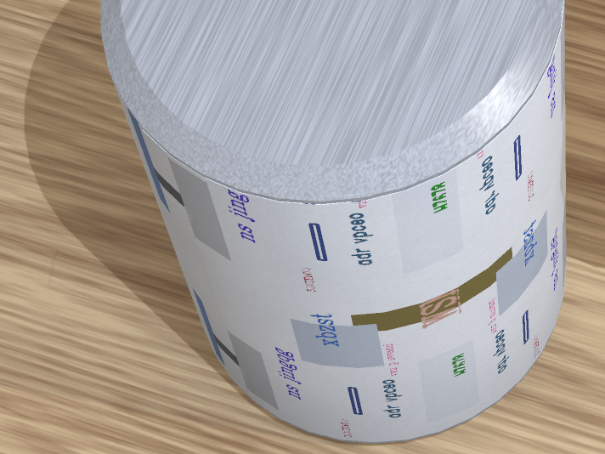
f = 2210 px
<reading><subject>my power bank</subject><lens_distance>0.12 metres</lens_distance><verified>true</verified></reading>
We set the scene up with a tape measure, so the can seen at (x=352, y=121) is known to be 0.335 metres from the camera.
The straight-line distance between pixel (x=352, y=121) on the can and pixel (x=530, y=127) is 0.031 metres.
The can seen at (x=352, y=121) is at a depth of 0.335 metres.
